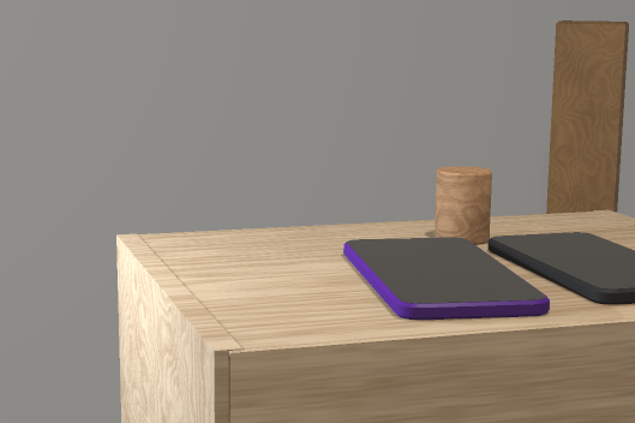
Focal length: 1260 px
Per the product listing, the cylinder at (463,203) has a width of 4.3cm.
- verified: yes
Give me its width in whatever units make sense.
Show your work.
Actual span ~ 4.3 cm (your figure)
No estimate is needed, so the answer is 4.3 cm.
